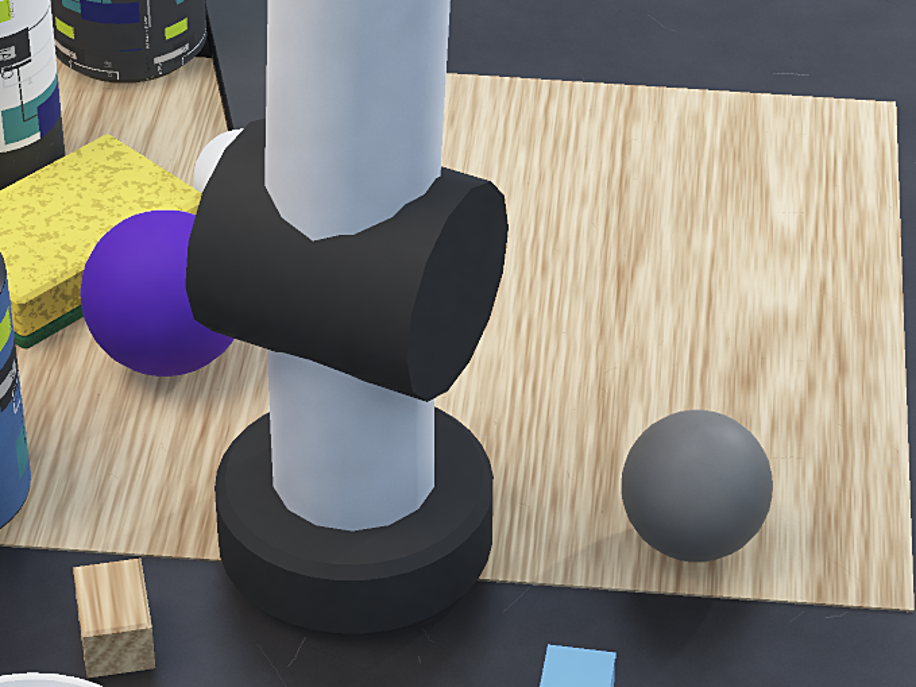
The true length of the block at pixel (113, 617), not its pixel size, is 40 millimeters.
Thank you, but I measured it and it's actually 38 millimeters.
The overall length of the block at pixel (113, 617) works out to 38 millimeters.
